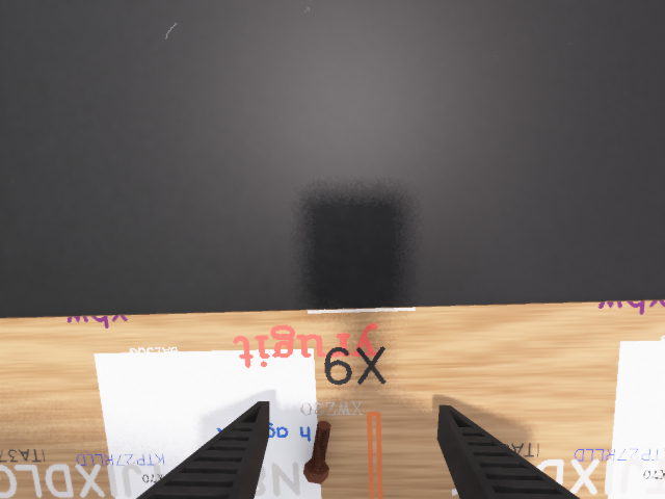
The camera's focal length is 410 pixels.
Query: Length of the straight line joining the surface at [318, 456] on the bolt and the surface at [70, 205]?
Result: roughly 5.7 inches
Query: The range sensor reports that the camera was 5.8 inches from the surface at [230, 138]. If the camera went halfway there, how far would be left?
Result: 2.9 inches
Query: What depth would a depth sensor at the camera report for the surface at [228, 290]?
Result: roughly 6.2 inches
